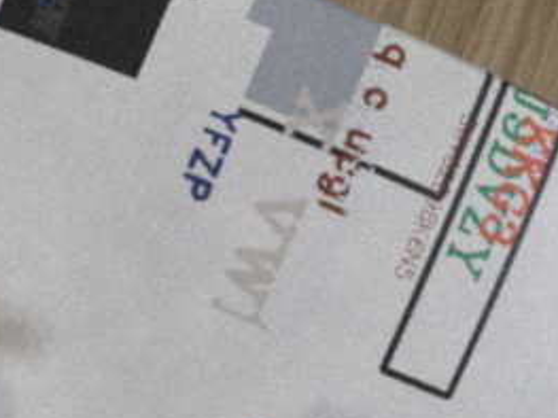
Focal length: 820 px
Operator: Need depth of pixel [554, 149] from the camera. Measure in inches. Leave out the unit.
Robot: 10
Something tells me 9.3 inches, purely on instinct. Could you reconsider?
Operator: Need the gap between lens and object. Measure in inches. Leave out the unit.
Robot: 10
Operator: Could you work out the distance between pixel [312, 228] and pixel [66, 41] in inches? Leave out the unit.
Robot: 3.8
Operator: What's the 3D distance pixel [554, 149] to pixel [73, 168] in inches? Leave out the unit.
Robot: 6
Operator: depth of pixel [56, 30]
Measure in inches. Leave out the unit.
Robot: 9.7
